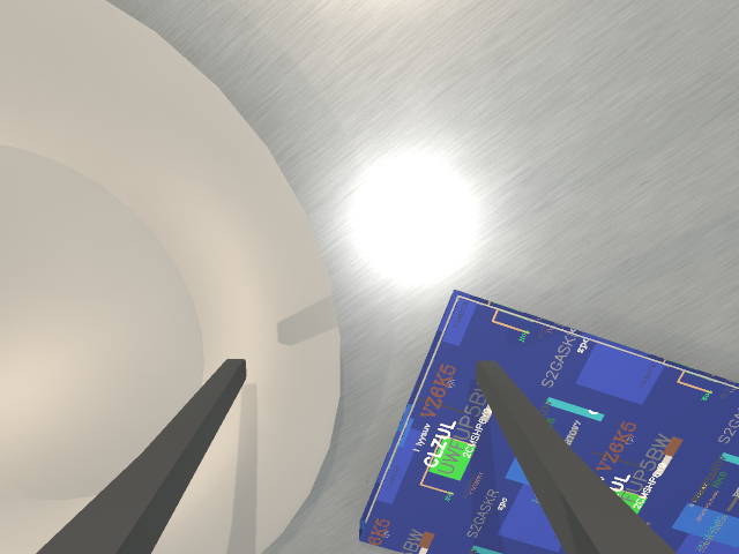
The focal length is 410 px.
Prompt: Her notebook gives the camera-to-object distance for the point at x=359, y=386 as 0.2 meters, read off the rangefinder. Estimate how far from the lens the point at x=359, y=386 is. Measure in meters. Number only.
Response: 0.2

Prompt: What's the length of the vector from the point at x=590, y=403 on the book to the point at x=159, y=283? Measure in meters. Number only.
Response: 0.201

